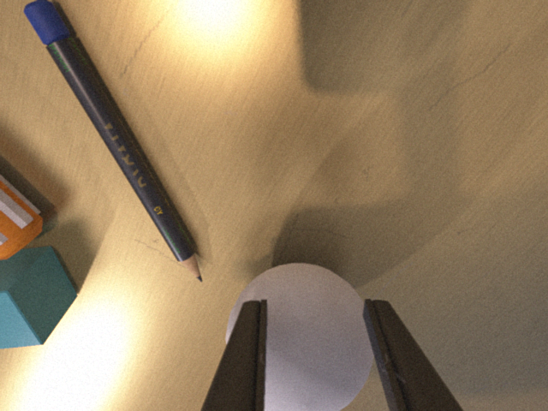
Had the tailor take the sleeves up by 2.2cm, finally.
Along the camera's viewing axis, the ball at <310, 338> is 9.9cm out.
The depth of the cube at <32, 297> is 12.4cm.
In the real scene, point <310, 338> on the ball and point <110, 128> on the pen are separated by 8.4cm, point to point.
